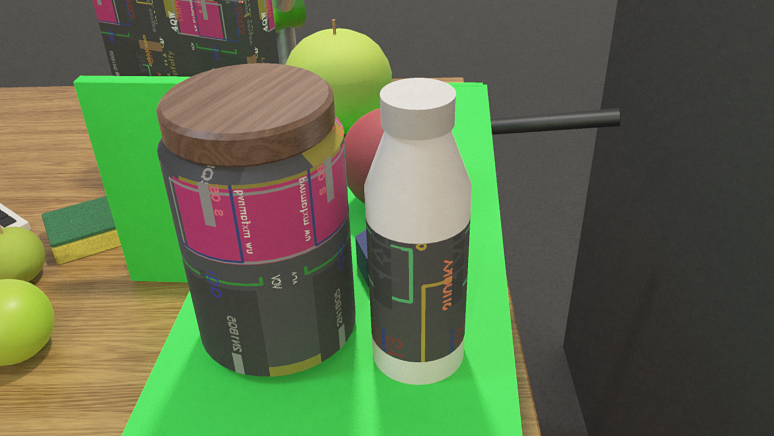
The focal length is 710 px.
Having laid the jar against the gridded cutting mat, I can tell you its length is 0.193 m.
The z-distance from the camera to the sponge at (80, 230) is 1.093 m.
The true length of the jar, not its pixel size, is 0.193 m.
